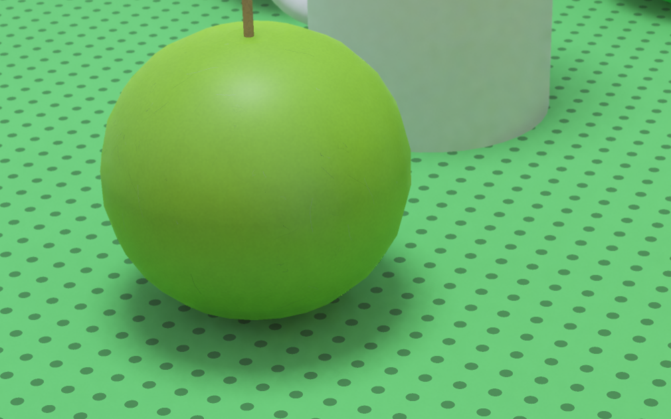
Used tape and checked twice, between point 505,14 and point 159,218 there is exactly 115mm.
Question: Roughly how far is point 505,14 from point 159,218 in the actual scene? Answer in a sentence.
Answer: Taking depth into account, point 505,14 and point 159,218 are 115mm apart.

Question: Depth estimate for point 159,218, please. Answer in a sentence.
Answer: The distance between the lens and point 159,218 is 272mm.

